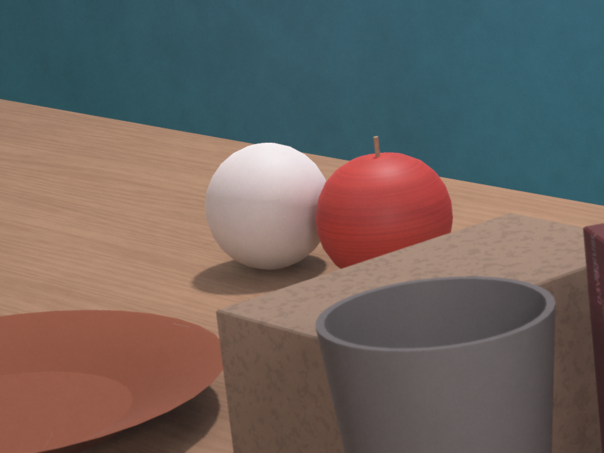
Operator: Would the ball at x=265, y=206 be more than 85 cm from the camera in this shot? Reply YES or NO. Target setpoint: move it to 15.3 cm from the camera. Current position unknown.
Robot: YES.
